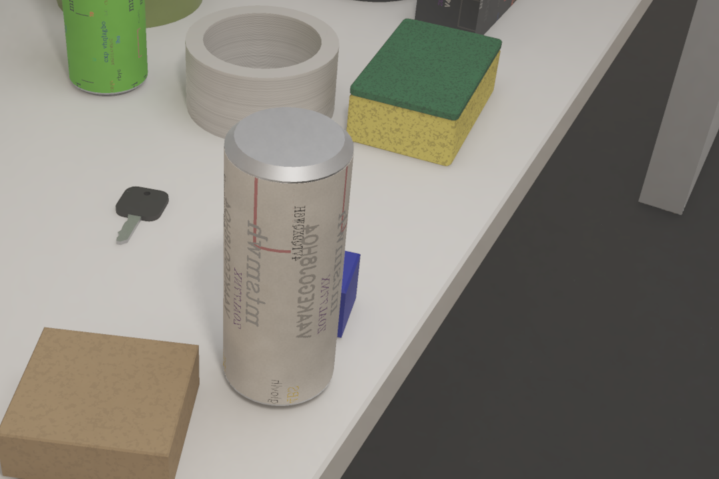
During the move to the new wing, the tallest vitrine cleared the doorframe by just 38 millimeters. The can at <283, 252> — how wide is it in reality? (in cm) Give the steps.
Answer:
Depth: about 45.3 cm
Edge pixels: (224, 256), (343, 256)
Size in the image = 343 - 224 = 119 px
Focal length: about 1070 px
True size = depth * size in the image / focal length = 45.3 * 119 / 1070 = 5.0 cm
